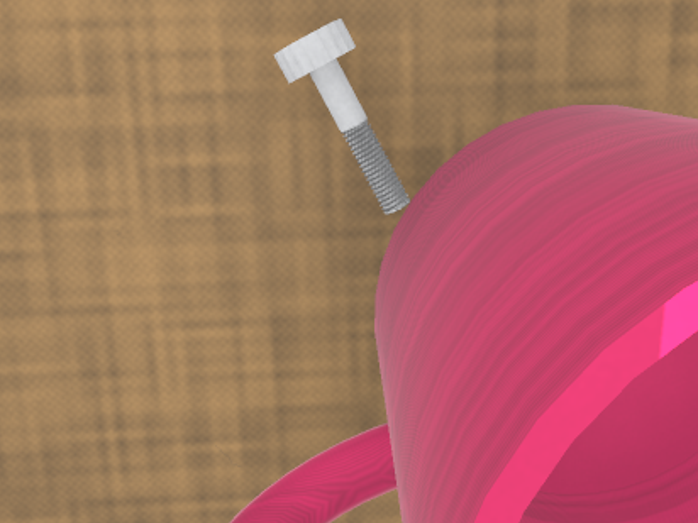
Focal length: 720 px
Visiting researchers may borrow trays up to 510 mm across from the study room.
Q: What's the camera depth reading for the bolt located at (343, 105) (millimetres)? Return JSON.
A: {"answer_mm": 112}
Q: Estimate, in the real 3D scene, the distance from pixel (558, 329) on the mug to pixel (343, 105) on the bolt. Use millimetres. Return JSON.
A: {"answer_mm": 67}
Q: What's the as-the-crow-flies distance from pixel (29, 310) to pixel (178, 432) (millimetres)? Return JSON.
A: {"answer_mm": 35}
